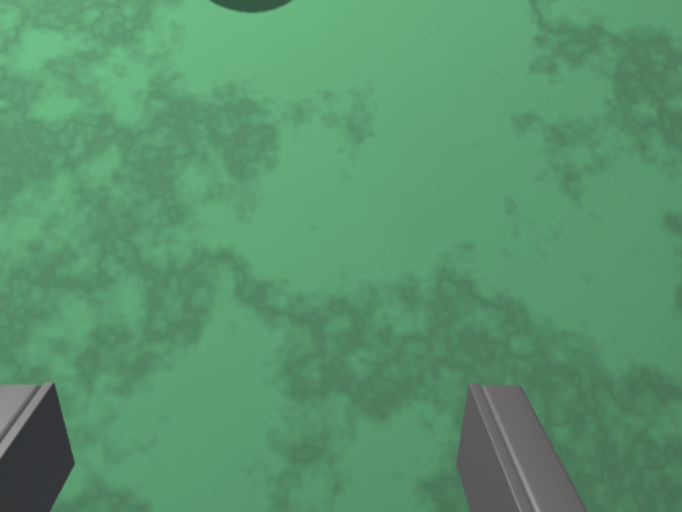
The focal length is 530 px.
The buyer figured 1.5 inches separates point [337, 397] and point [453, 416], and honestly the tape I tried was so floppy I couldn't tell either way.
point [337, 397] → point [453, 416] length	1.3 inches.
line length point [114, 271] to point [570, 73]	6.1 inches.
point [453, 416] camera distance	5.8 inches.
